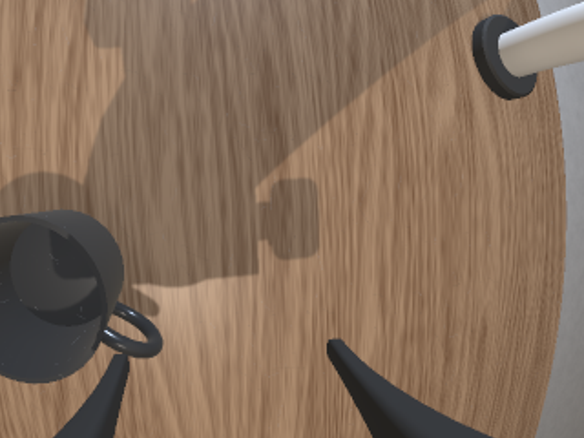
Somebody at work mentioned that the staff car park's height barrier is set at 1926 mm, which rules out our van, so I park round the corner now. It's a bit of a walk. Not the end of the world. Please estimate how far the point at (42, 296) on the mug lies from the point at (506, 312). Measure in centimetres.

44.4 centimeters.

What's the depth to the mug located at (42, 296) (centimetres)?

25.1 centimeters.

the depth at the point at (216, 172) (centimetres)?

29.1 centimeters.

